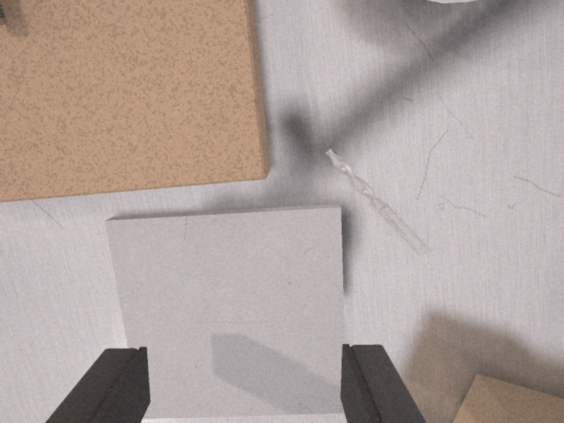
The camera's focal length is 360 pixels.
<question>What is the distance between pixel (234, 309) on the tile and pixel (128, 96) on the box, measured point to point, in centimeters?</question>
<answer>Roughly 8.9 cm.</answer>
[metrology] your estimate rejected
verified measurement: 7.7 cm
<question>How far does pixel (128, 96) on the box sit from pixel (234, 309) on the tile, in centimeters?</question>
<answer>I get 7.7 cm.</answer>
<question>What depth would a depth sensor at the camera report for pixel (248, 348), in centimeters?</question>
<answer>Depth: 13.2 cm.</answer>
